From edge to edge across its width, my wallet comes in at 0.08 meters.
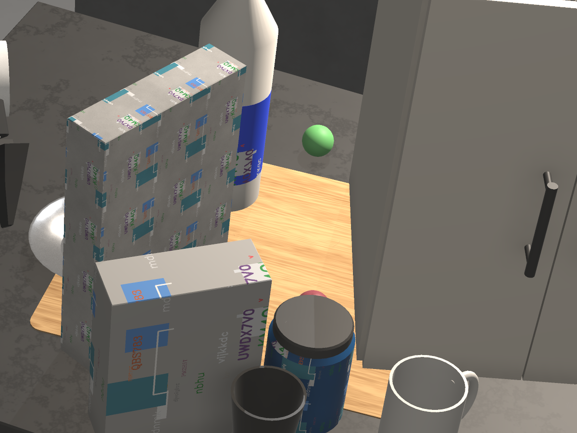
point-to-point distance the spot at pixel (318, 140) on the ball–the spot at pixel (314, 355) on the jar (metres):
0.48
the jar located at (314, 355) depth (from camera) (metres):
1.67
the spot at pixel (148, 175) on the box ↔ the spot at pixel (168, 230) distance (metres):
0.1
